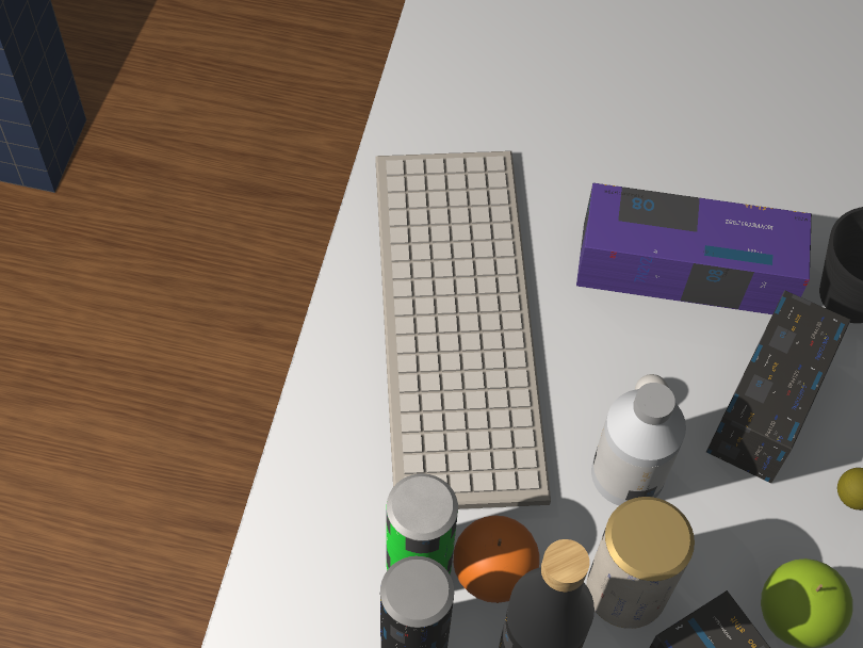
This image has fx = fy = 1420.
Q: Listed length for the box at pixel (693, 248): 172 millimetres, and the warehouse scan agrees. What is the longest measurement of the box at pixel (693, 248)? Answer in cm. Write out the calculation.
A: Real size = 17.2 cm (your figure)
No estimate is needed, so the answer is 17.2 cm.
